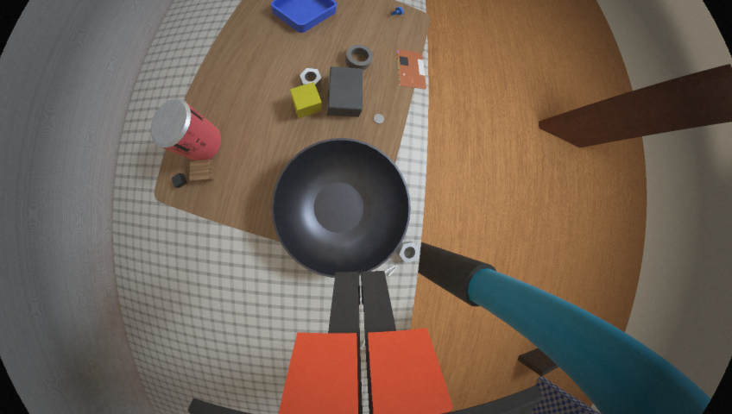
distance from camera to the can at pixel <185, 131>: 23.2 cm
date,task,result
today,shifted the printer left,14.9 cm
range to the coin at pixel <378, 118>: 40.1 cm
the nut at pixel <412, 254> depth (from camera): 40.8 cm
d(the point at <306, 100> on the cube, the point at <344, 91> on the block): 6.2 cm
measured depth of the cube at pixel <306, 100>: 34 cm
